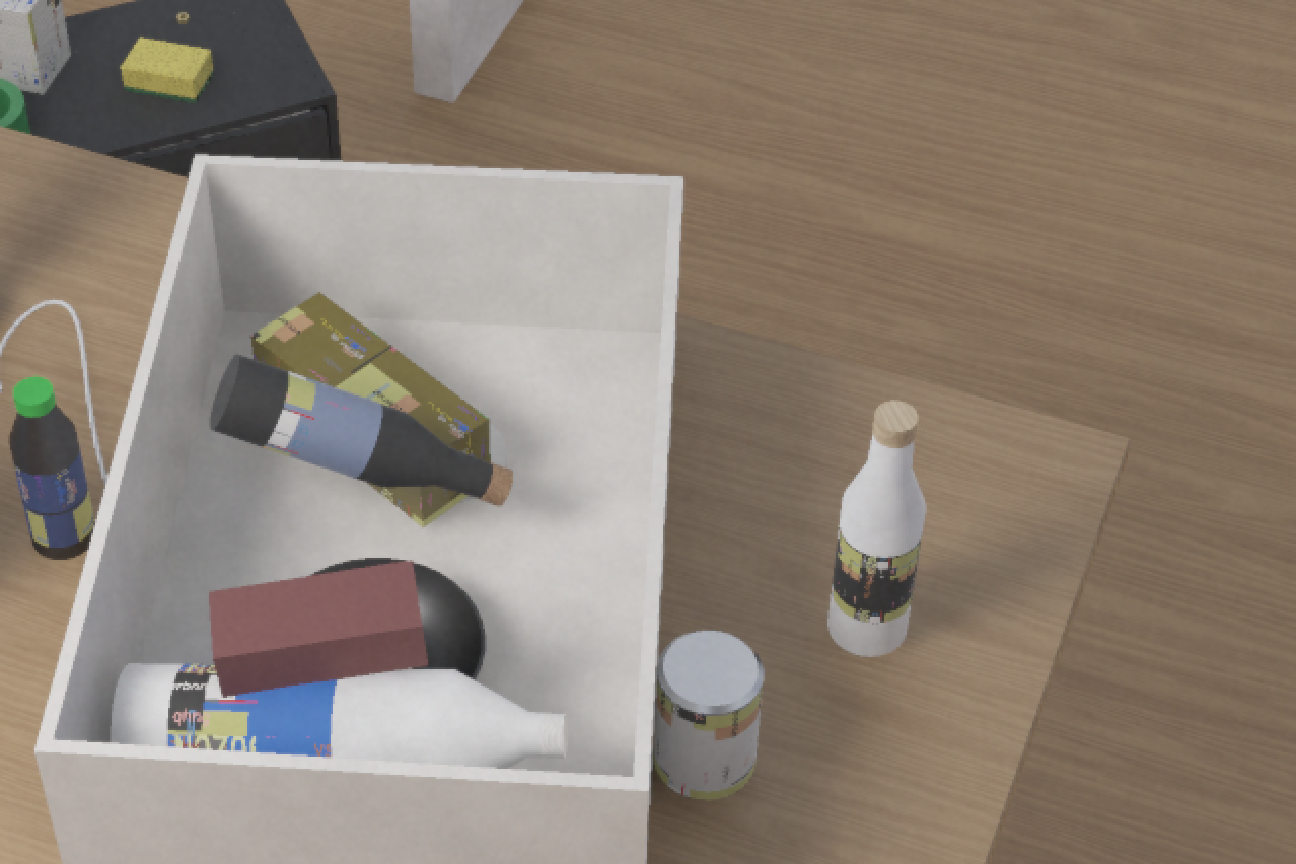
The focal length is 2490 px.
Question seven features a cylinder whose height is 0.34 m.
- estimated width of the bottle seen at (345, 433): 0.06 m
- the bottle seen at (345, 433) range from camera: 1.85 m
